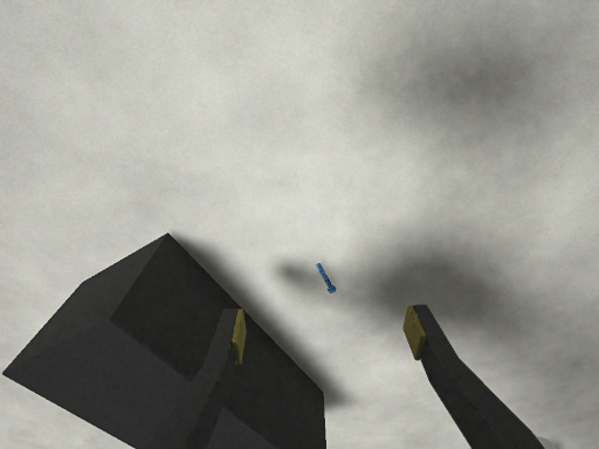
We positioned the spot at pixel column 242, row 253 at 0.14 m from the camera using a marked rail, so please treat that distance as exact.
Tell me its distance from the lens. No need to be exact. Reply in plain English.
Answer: The answer is 0.14 m.
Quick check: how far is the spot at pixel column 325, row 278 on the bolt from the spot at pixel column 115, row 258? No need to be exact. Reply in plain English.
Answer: It comes to 0.1 m.
